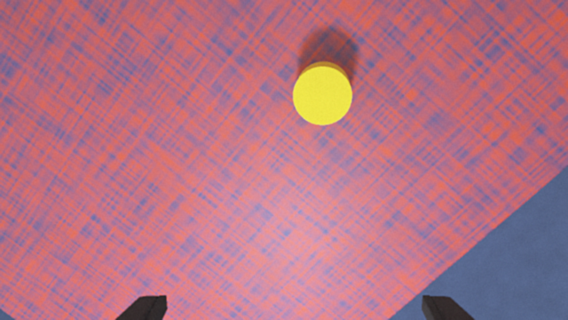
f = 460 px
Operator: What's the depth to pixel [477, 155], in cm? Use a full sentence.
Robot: The scene depth at pixel [477, 155] is 42.4 centimetres.
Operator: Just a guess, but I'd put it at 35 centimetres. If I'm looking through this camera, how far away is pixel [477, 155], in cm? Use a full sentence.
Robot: The distance from the camera to pixel [477, 155] is 42.4 centimetres.
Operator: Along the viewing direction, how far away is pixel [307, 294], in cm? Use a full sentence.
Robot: The depth of pixel [307, 294] is 48.9 centimetres.
